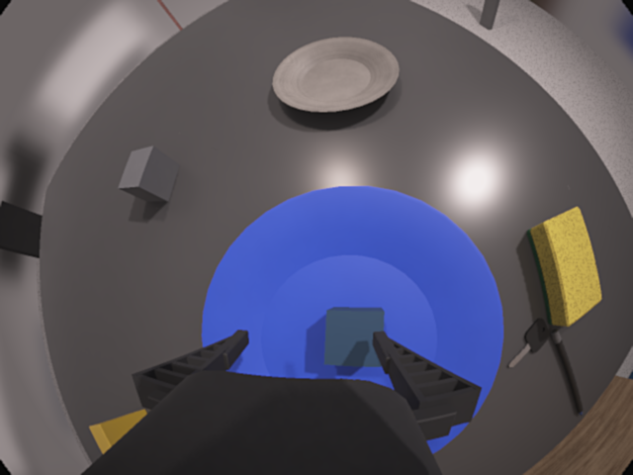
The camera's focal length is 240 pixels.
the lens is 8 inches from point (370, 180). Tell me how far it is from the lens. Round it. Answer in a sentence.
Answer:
I'll go with the given 8 inches.
